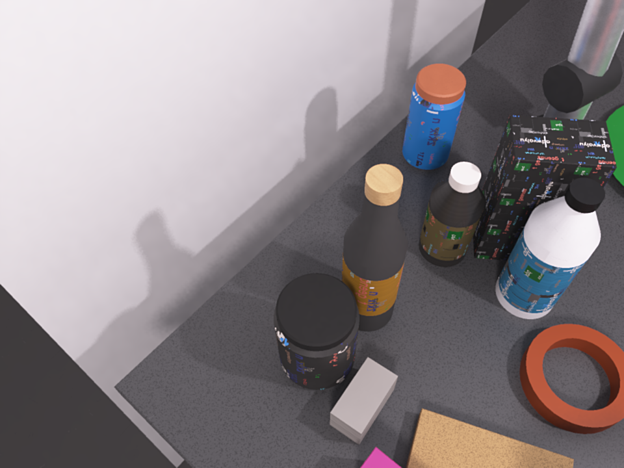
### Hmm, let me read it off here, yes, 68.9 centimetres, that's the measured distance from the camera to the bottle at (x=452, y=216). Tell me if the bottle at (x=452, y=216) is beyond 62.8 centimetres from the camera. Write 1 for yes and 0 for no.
1

